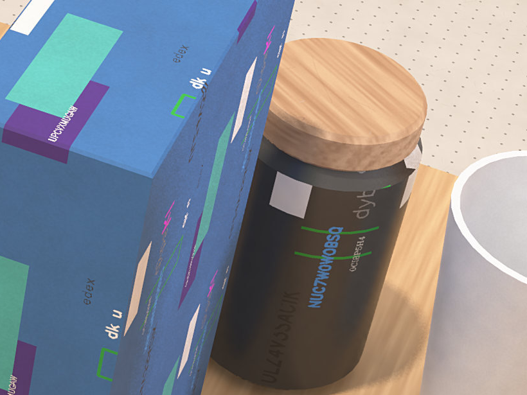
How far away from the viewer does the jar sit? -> 72.5 cm.
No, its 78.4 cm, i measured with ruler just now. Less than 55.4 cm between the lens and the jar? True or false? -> False.
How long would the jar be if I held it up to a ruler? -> 14 cm.
